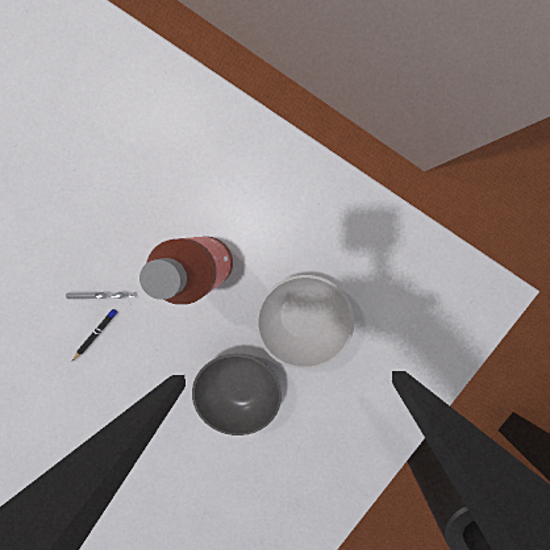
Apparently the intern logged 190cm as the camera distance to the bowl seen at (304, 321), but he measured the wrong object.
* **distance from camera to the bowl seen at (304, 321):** 34cm
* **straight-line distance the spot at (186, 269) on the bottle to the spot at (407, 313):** 25cm
